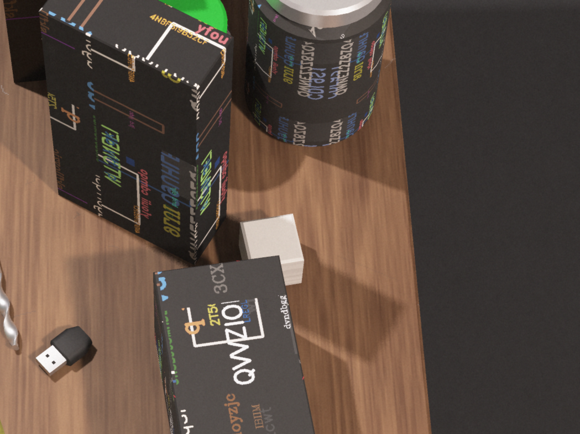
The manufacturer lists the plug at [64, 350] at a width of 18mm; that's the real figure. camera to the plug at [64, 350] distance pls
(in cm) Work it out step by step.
True size = 1.8 cm (as stated)
Edge pixels: (54, 338), (73, 363)
Size in pixels = sqrt((73 - 54)**2 + (363 - 338)**2) = 31 px
Focal length ~ 2000 px
Depth = focal length * true size / size in pixels = 2000 * 1.8 / 31 = 116.1 cm
